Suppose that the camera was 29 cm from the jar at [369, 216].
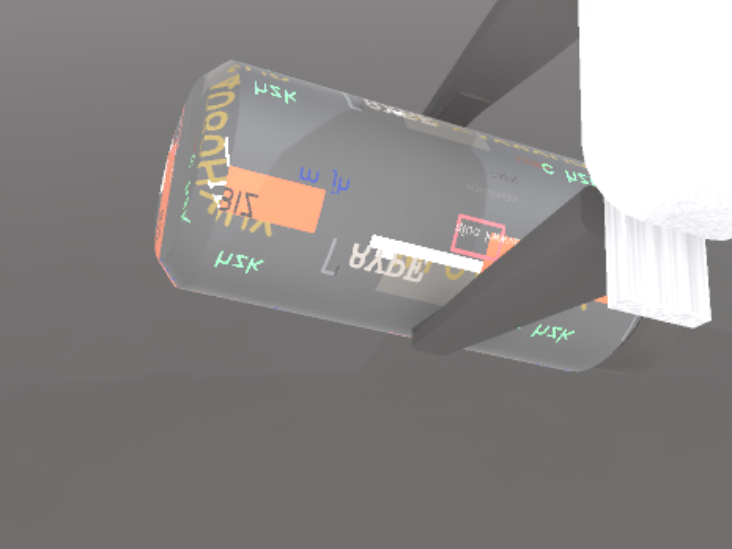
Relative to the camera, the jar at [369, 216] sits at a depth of 29 cm.
